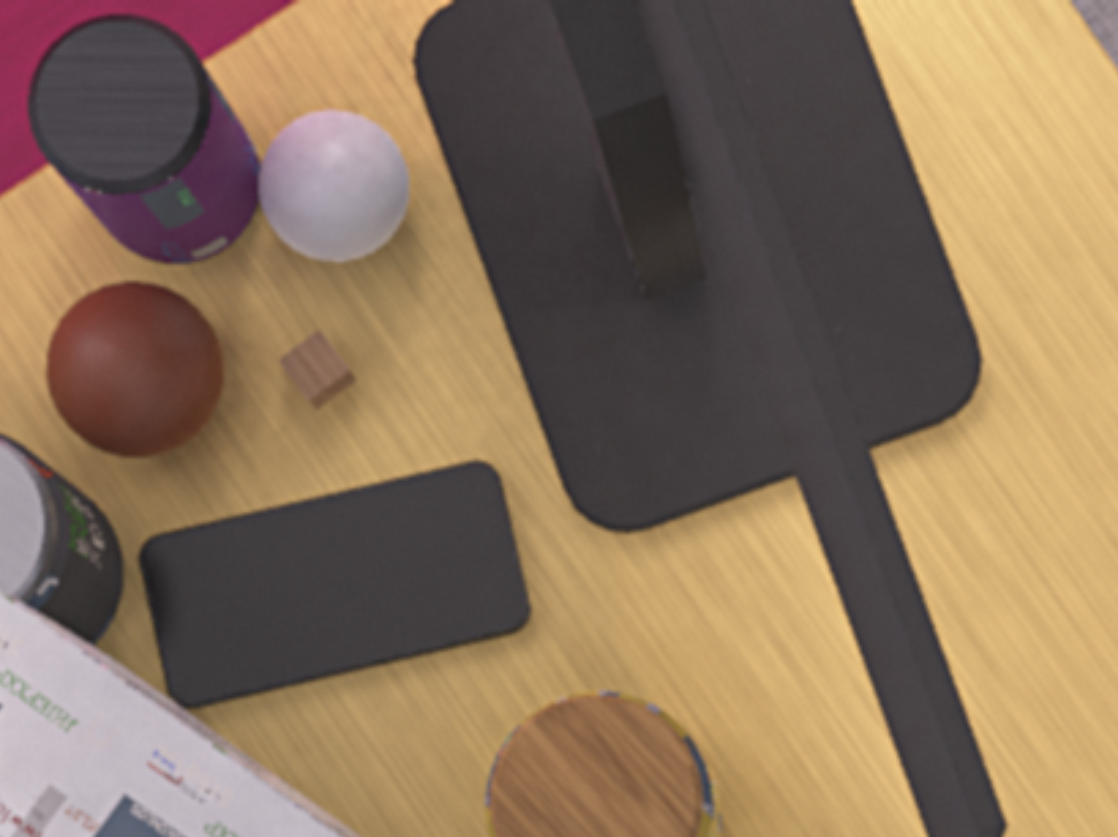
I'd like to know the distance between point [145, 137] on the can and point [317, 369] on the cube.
Roughly 0.13 m.

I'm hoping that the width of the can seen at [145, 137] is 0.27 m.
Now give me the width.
About 0.06 m across.

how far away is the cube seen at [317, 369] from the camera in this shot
Around 1.5 m.

